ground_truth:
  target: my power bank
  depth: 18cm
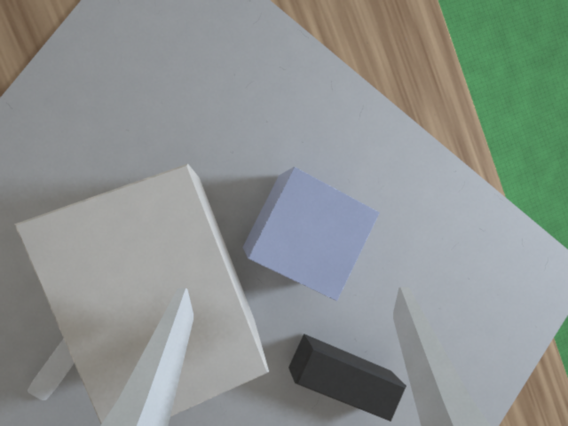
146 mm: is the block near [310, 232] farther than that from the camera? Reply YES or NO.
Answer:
YES
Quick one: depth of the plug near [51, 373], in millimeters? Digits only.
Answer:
208
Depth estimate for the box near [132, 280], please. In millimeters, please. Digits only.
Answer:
147
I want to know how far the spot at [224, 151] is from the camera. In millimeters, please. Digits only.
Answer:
228
